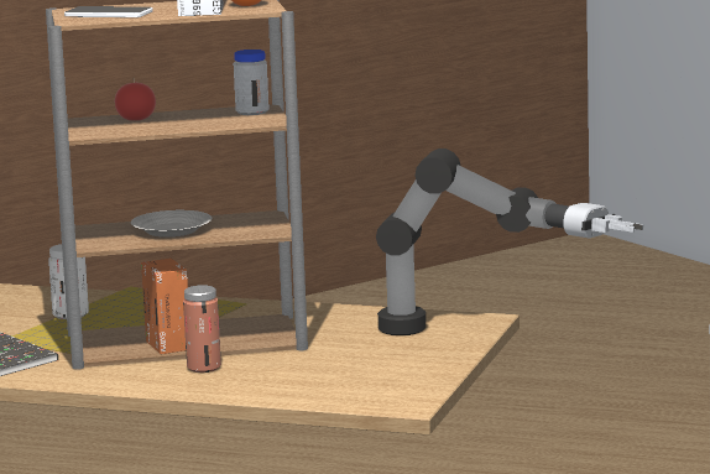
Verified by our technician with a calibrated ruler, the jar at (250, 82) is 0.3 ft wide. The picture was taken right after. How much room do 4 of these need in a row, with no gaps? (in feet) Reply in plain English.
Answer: That comes to 1.2 ft.
